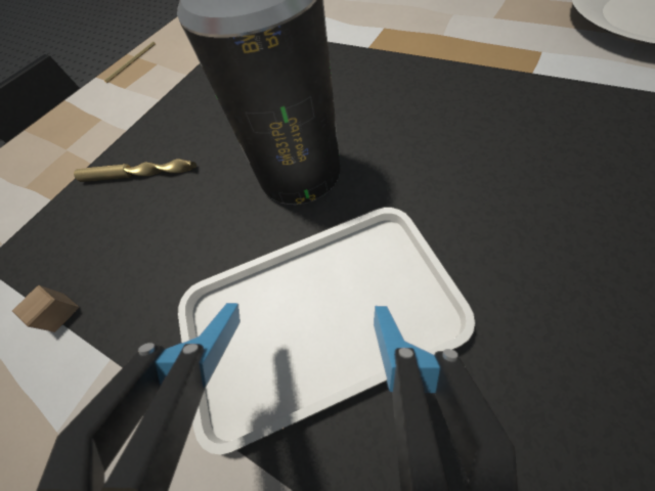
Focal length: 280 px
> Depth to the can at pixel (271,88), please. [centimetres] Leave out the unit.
13.1
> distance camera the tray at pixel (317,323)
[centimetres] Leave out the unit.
16.9
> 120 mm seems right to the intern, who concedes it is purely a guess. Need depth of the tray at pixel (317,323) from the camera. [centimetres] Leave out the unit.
16.9
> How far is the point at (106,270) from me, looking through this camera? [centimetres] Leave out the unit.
20.7
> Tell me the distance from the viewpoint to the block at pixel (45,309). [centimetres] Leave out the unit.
17.7
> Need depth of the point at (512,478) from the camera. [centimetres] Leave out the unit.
6
